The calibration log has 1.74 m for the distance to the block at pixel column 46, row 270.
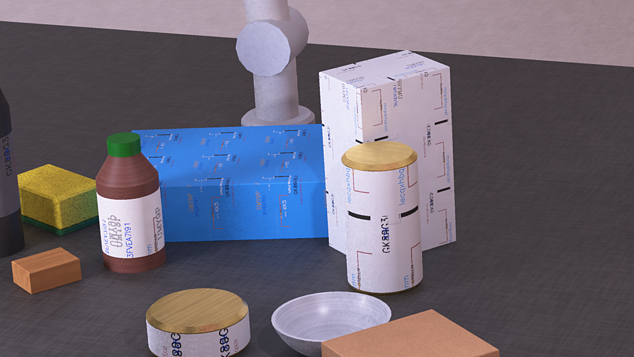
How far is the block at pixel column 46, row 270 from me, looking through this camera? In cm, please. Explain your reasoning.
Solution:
Distance = 174.0 cm (as stated)
Answer: 174.0 cm
